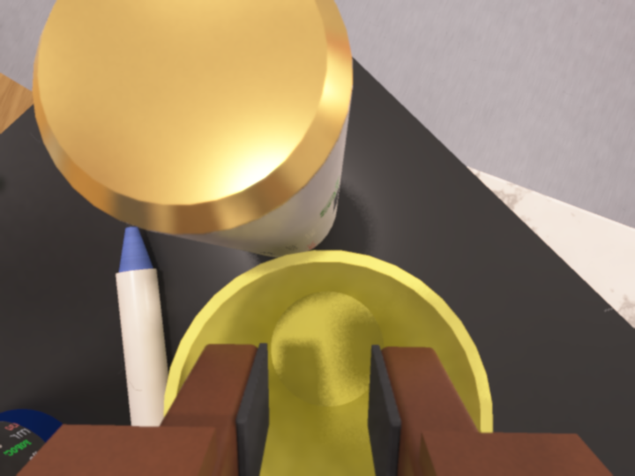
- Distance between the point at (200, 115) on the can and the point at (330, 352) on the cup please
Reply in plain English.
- Close to 14.6 centimeters.
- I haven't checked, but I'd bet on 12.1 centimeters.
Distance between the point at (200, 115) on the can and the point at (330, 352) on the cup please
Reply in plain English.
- That's roughly 14.6 centimeters.
